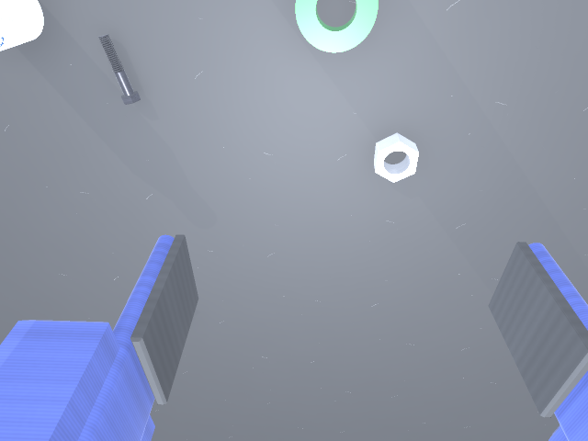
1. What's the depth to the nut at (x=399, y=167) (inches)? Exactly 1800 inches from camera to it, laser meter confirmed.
About 15.2 inches, going by the photo. Is 1800 inches a typo?
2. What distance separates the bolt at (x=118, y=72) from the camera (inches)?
13.9 inches
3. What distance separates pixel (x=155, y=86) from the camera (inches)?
14.6 inches
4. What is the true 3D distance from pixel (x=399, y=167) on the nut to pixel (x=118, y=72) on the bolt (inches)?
11 inches
